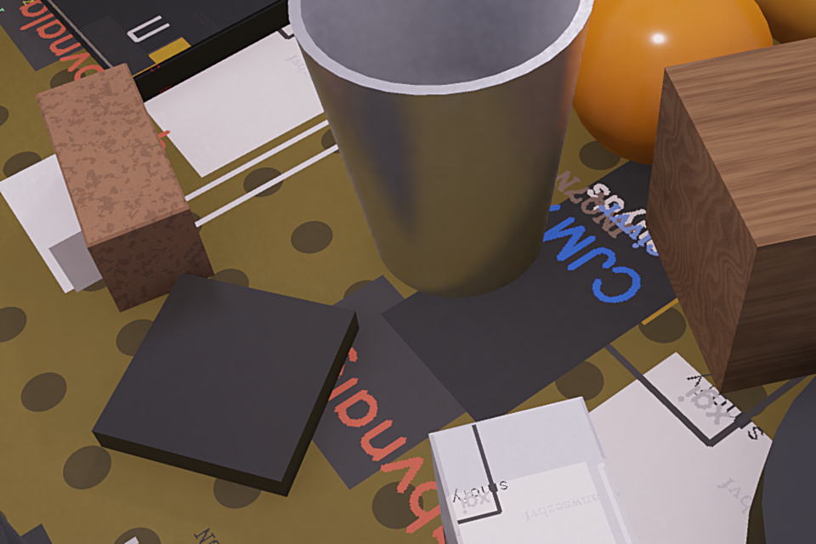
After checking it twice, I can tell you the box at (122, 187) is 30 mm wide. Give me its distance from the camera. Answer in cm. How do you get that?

Physical span = 3.0 cm (given)
Endpoints: (73, 205), (171, 166)
Apparent span = √((171 − 73)² + (205 − 166)²) = 105 px
Focal length ≈ 1080 px
Distance from the camera = focal length × physical span / apparent span = 1080 × 3.0 / 105 = 30.9 cm
